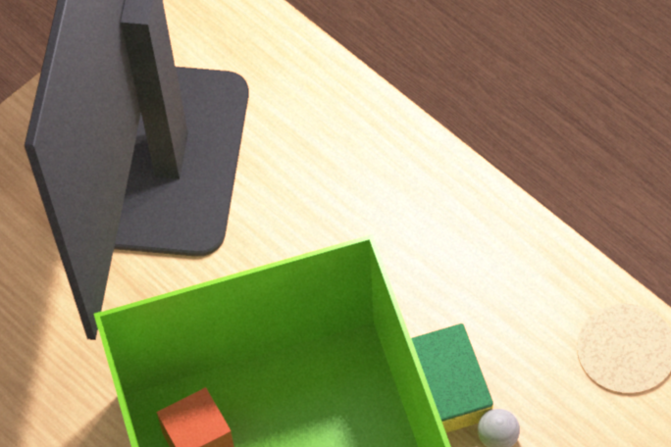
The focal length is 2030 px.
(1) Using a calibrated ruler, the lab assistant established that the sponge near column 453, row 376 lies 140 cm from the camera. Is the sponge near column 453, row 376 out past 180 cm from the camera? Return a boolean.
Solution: False
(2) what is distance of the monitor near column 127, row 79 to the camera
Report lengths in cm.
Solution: About 138 cm.
